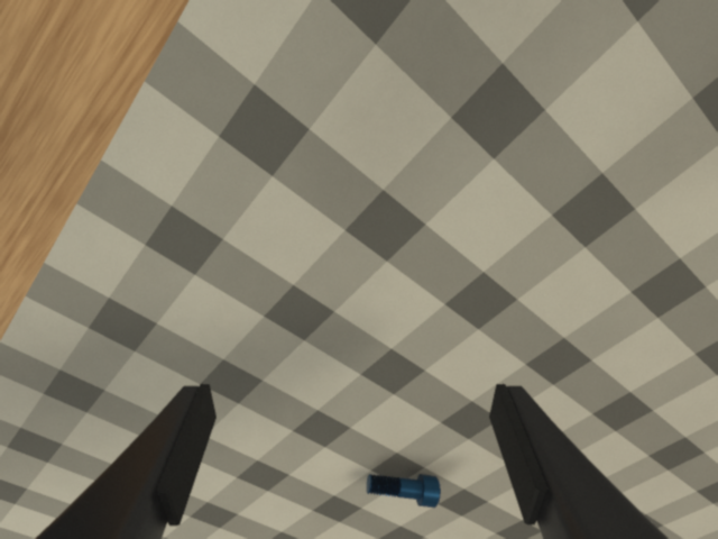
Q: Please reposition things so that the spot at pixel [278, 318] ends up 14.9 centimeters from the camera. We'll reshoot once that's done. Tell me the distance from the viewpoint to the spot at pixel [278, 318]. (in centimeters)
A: About 14.5 centimeters.
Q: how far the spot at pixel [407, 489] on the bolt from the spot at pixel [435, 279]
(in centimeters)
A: About 10 centimeters.
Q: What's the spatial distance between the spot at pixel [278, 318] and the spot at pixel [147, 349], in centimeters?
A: About 4.8 centimeters.
